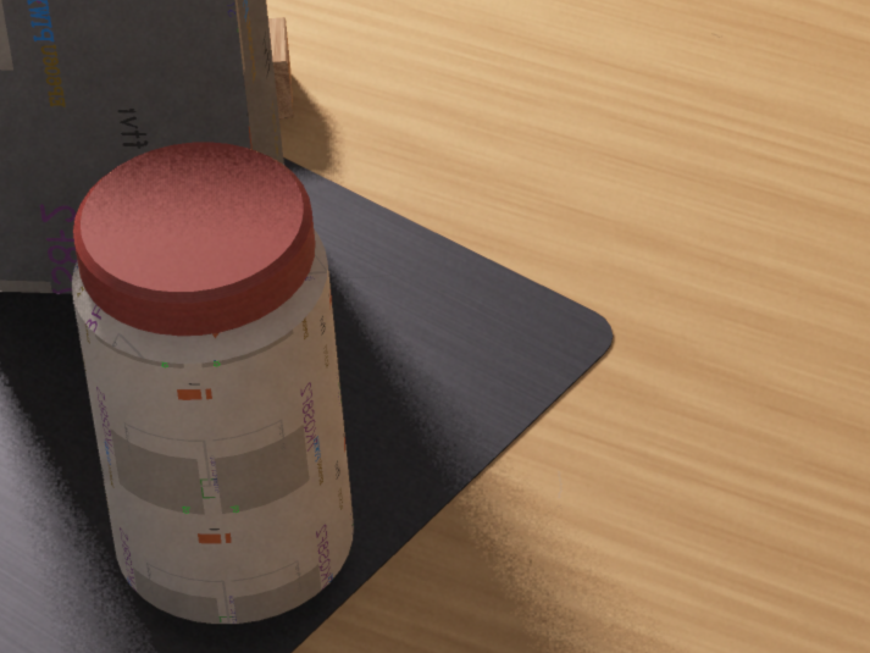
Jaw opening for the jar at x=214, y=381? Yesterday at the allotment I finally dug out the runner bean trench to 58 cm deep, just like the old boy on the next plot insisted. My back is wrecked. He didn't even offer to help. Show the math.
Depth ≈ 86.4 cm
Opposite edges: (90, 402), (337, 364)
Size in pixels = √((337 − 90)² + (402 − 364)²) = 250 px
Focal length ≈ 3370 px
Real size = depth × size in pixels / focal length = 86.4 × 250 / 3370 = 6.4 cm
